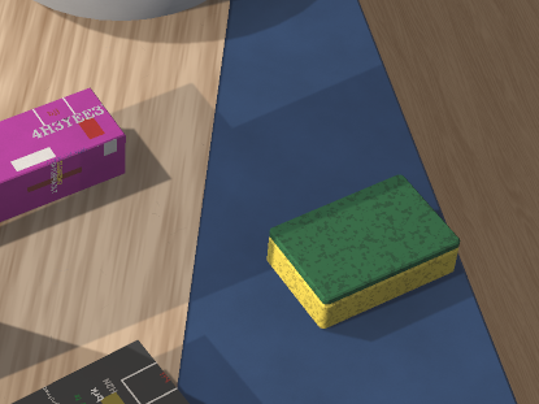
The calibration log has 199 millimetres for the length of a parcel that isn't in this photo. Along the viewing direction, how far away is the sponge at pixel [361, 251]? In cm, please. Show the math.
Physical size ≈ 9.8 cm
Endpoints: (286, 283), (438, 216)
Apparent size = √((438 − 286)² + (283 − 216)²) = 166 px
Focal length ≈ 1870 px
Distance = focal length × physical size ÷ apparent size = 1870 × 9.8 ÷ 166 = 110.4 cm
